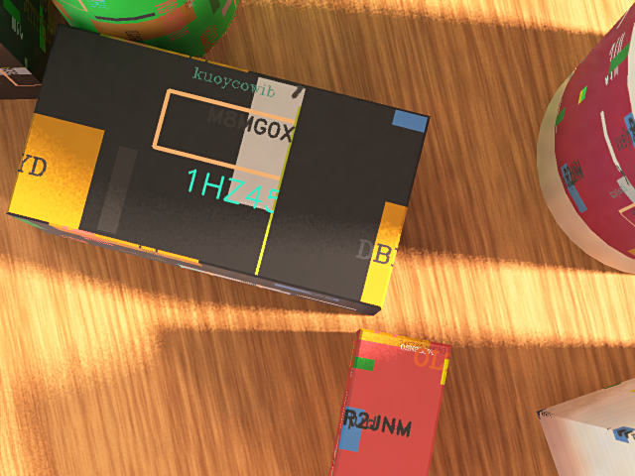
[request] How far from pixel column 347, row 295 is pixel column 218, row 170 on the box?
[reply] 5.7 cm
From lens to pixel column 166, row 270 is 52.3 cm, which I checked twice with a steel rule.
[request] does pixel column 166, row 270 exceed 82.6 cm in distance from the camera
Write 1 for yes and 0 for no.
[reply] 0
